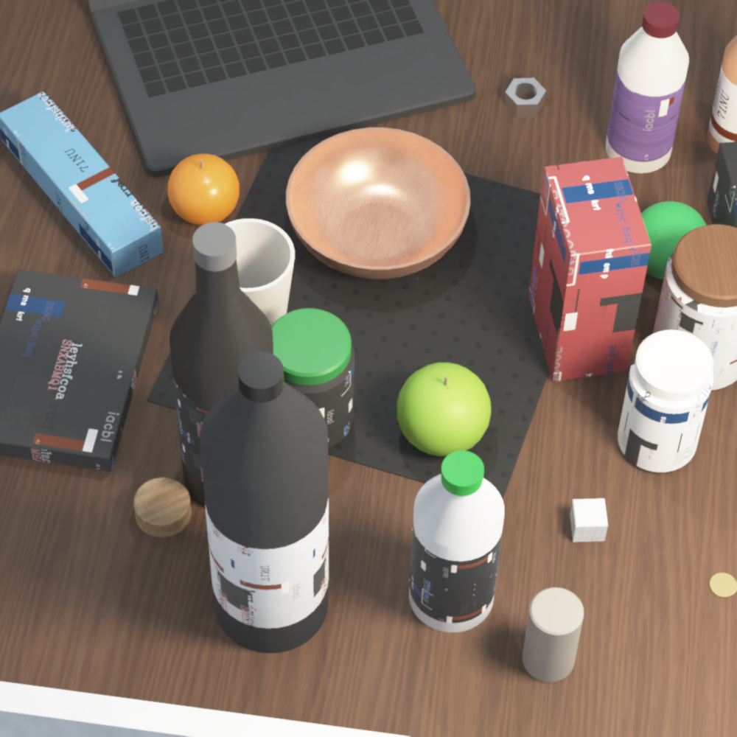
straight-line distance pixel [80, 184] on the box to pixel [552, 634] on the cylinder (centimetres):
60
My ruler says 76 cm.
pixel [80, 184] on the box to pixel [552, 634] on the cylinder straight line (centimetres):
76
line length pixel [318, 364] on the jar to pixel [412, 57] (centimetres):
55
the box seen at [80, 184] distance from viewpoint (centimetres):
239
